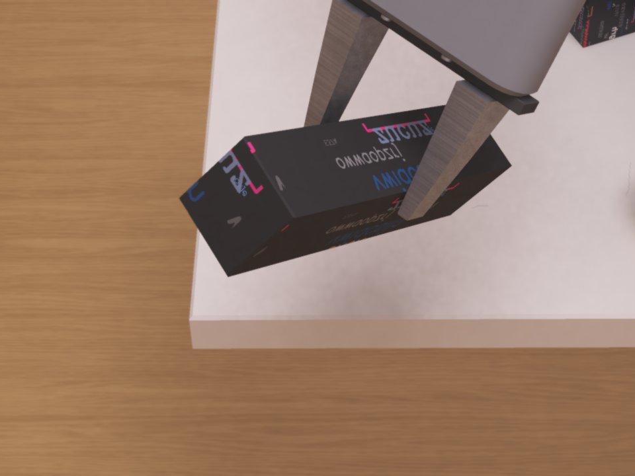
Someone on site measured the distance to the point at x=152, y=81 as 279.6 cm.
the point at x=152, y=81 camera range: 279.6 cm
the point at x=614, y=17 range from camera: 120.4 cm
